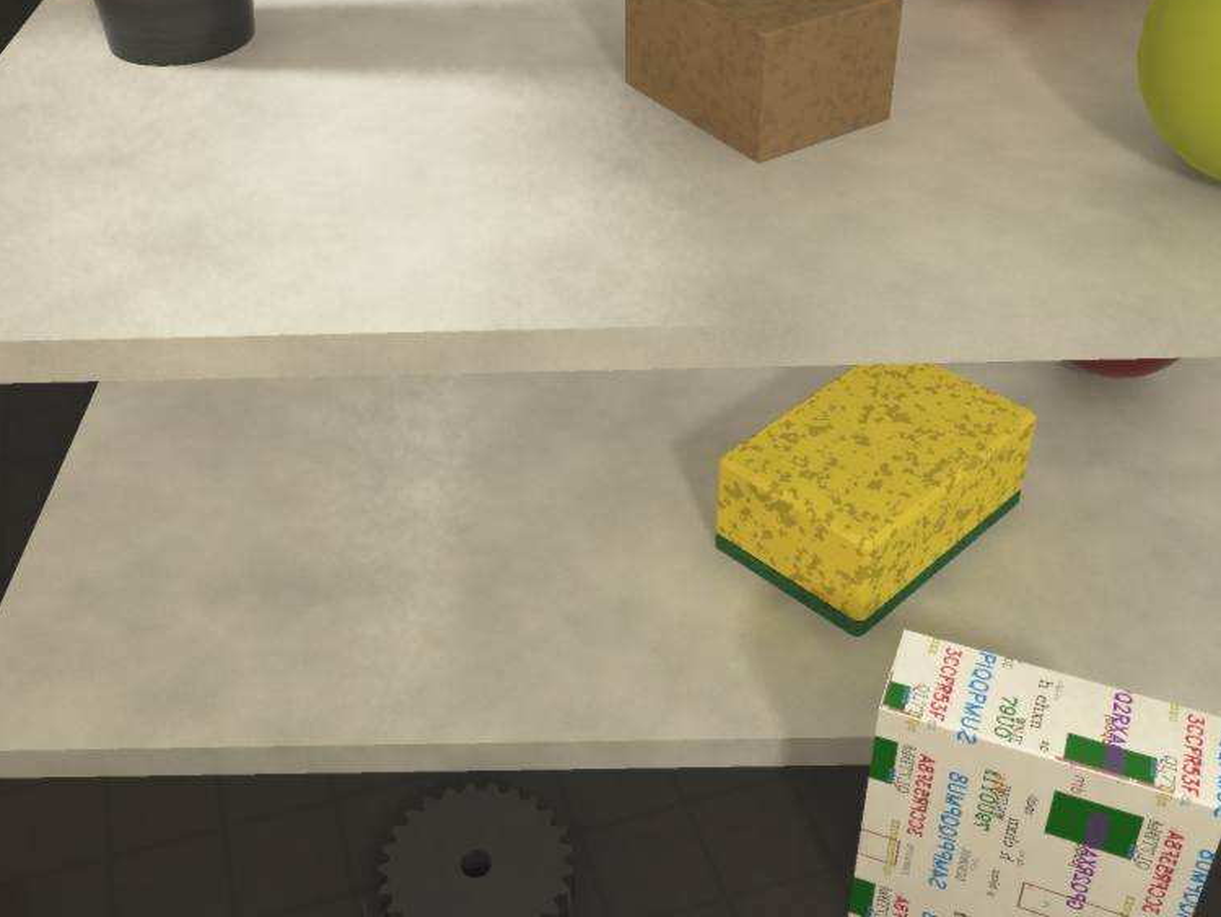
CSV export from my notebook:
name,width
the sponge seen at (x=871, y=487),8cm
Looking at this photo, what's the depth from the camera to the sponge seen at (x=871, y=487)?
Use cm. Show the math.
Real span = 8.0 cm (given)
Opposite edges: (806, 399), (946, 564)
Span in the image = √((946 - 806)² + (564 - 399)²) = 216 px
Focal length ≈ 1440 px
Distance = focal length · real span / span in the image = 1440 · 8.0 / 216 = 53.3 cm
